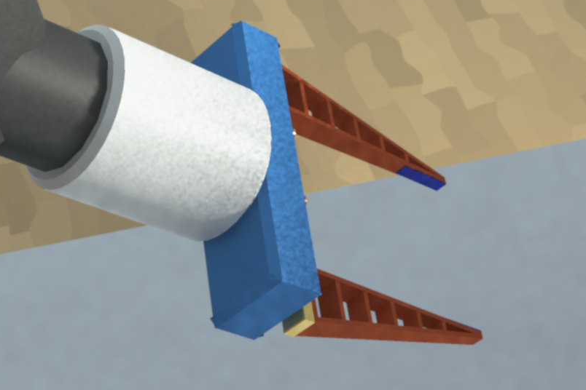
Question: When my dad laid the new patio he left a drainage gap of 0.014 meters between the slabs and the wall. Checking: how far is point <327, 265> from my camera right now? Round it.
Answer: 1.07 meters

